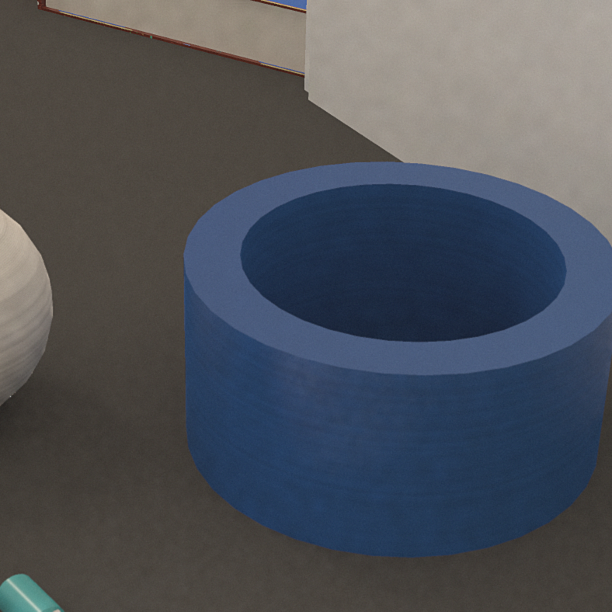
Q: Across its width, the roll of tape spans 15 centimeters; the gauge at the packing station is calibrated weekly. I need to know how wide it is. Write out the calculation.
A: True size = 15.0 cm (from the question)
There's nothing to calculate: the width is 15.0 cm.
